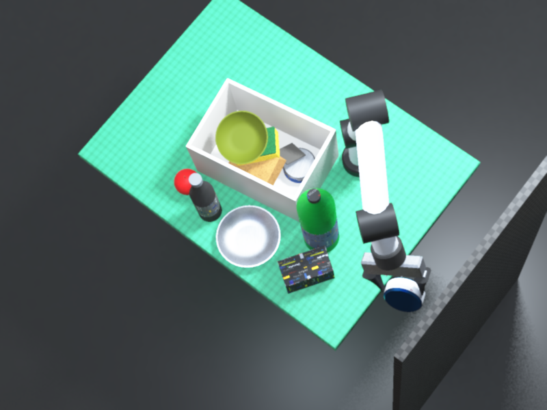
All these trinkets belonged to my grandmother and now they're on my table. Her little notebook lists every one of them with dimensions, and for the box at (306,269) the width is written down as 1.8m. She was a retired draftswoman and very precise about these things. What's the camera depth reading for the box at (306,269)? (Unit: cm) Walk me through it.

1.8m can't be right, so I'll go by the picture.
Physical size ≈ 8.0 cm
Edge pixels: (301, 254), (311, 285)
Apparent size = sqrt((311 - 301)^2 + (285 - 254)^2) = 33 px
Focal length ≈ 1110 px
Depth = focal length * physical size / apparent size = 1110 * 8.0 / 33 = 269.1 cm
